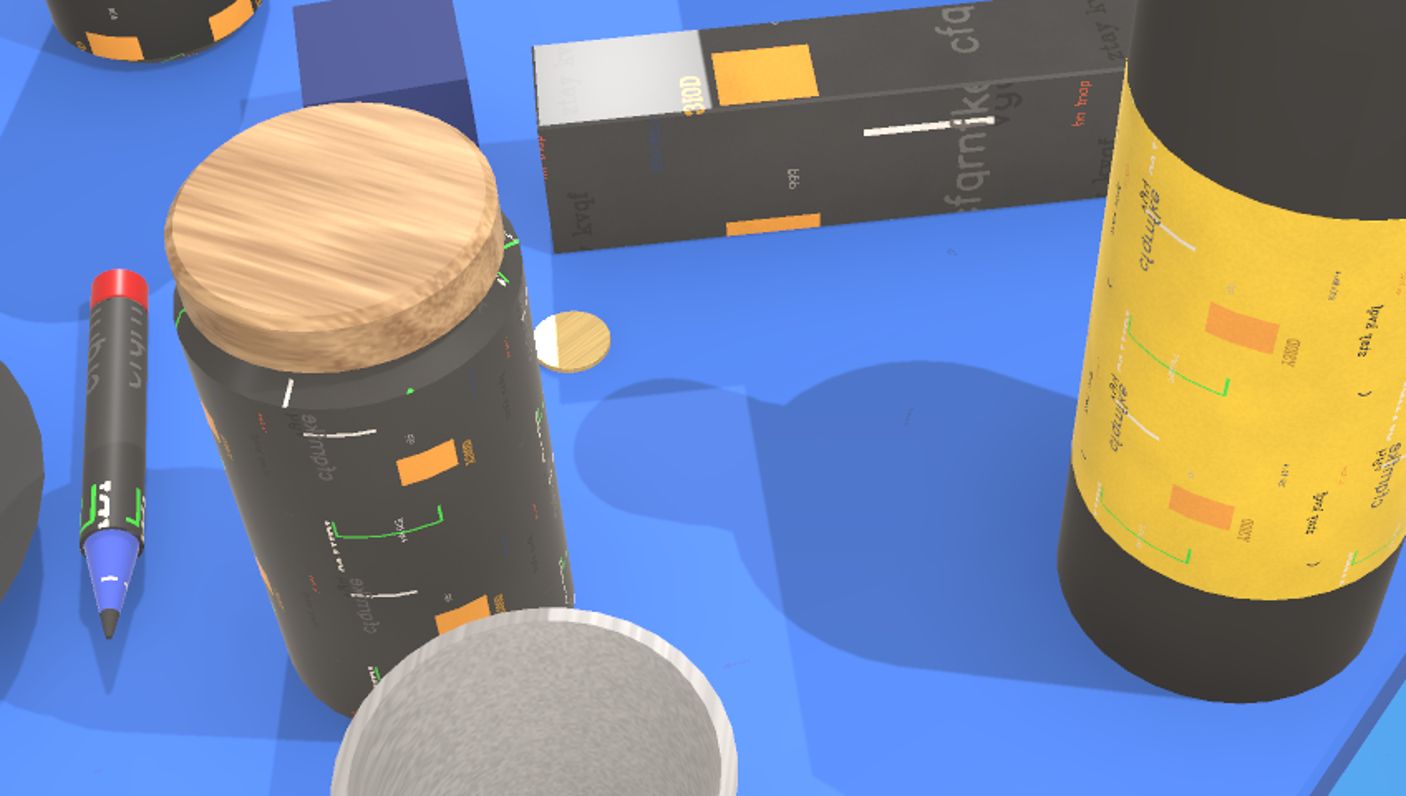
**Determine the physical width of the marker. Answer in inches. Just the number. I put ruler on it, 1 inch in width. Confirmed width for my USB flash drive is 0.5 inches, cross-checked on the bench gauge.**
1

